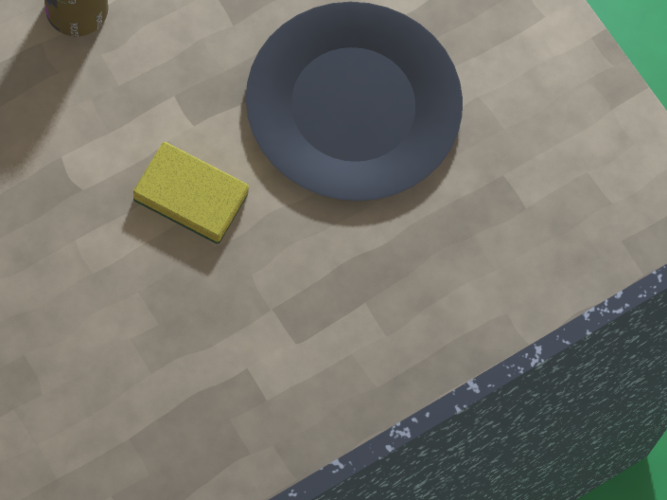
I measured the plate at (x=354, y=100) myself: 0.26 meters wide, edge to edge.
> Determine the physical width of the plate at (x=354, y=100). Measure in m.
0.26 meters, going by the figure you gave.
